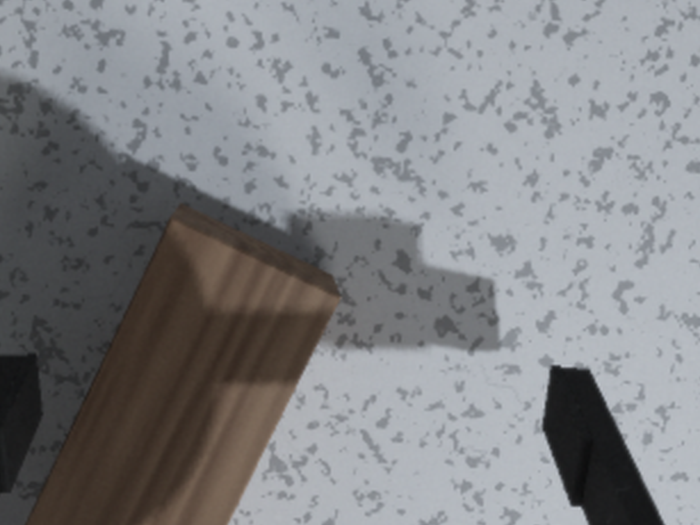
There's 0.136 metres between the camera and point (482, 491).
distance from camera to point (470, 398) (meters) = 0.134
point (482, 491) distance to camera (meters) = 0.136
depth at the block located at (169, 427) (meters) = 0.116
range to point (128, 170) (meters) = 0.124
